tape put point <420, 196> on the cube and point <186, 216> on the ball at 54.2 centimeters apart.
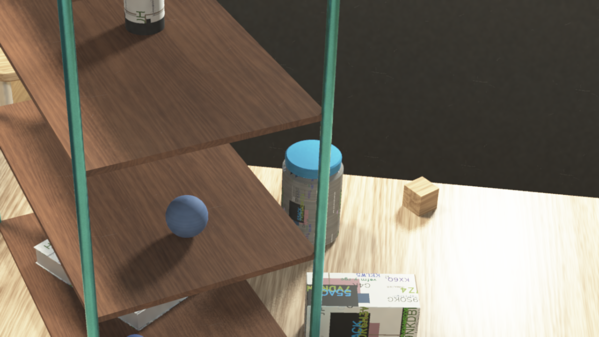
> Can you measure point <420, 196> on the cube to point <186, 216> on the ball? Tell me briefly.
It's 54.2 centimeters, as stated.
